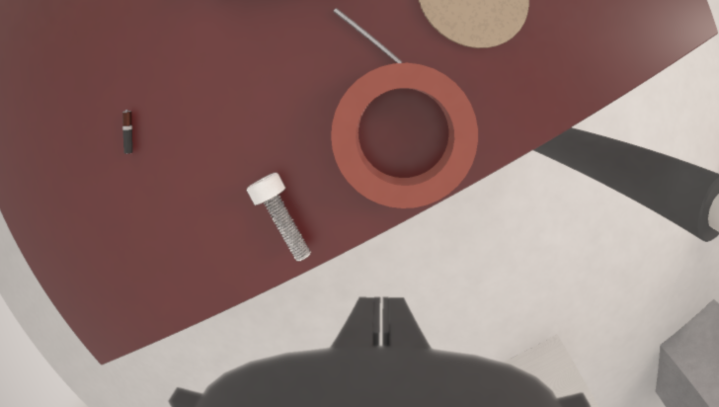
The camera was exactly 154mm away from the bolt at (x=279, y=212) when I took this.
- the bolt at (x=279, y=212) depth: 154mm
